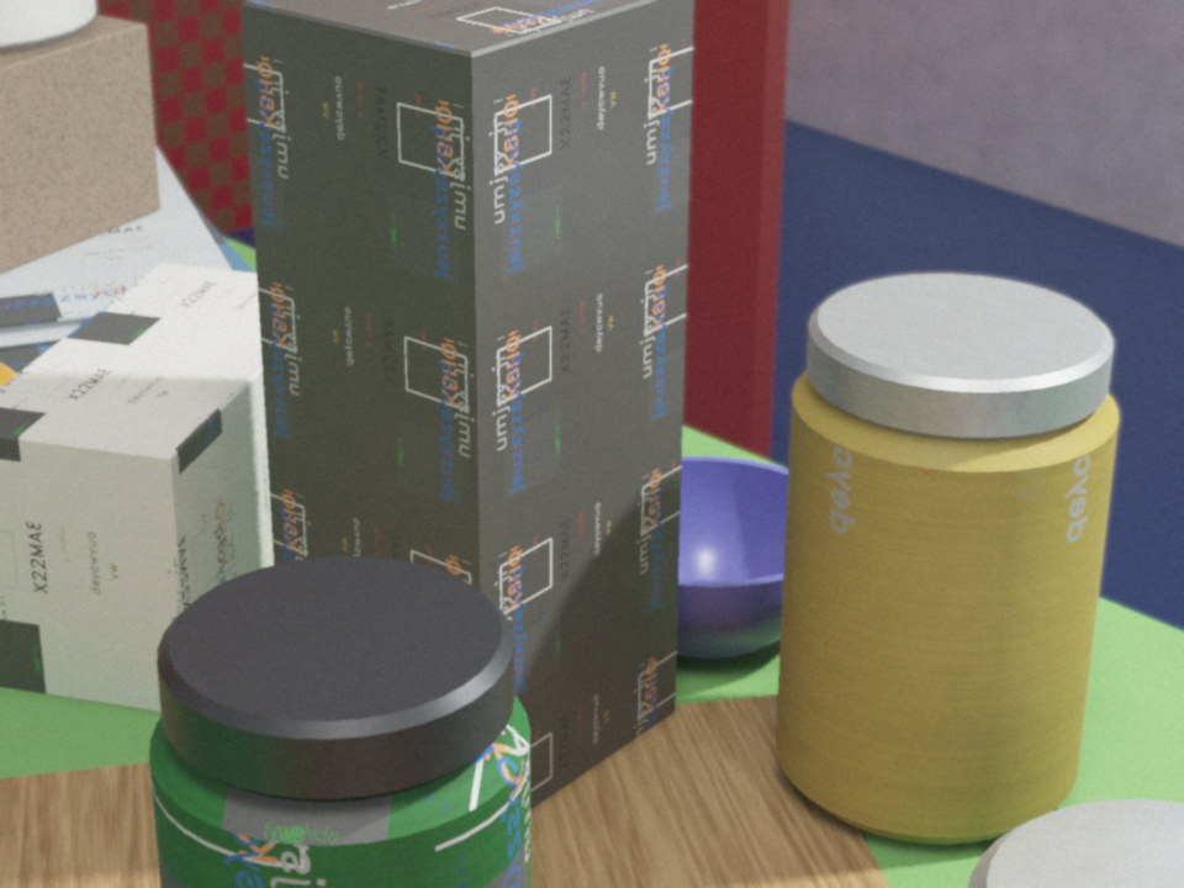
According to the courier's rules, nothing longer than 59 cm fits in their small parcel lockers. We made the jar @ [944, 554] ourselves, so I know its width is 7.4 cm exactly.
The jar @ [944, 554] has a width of 7.4 cm.
